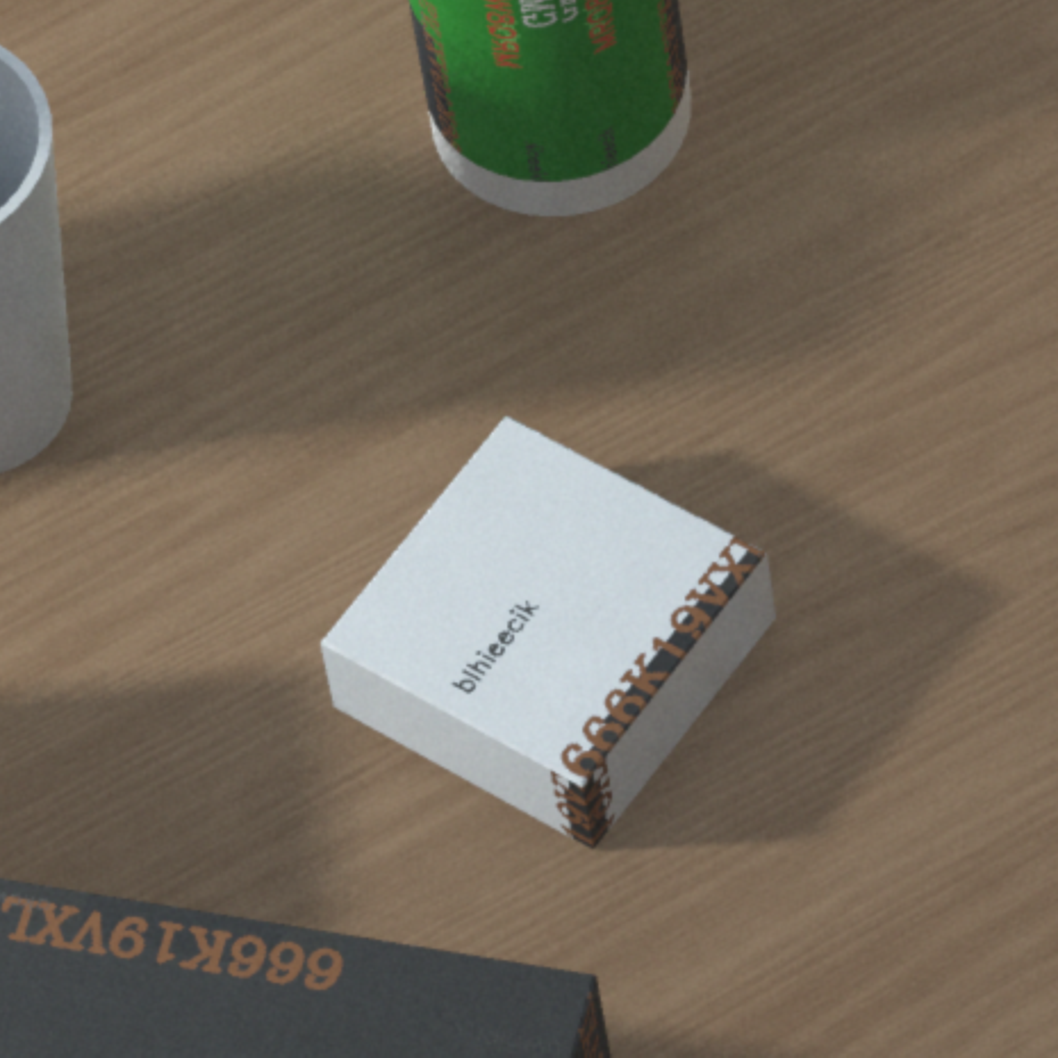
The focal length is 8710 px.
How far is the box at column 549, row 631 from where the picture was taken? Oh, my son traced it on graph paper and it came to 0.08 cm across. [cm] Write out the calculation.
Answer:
0.08 cm can't be right, so I'll go by the picture.
Real size ≈ 8.4 cm
Edge pixels: (398, 546), (699, 712)
Size in pixels = √((699 − 398)² + (712 − 546)²) = 344 px
Depth = focal length × real size / size in pixels = 8710 × 8.4 / 344 = 212.7 cm
